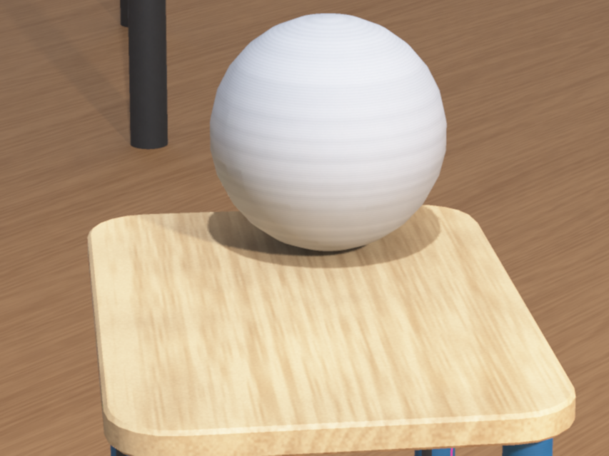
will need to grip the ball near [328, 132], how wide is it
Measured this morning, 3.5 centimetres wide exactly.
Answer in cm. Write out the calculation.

True size = 3.5 cm (your figure)
Answer: 3.5 cm
